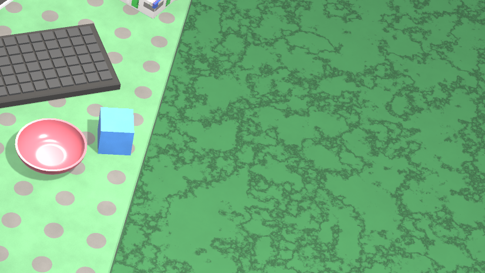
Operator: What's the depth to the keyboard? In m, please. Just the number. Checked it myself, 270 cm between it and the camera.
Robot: 2.7
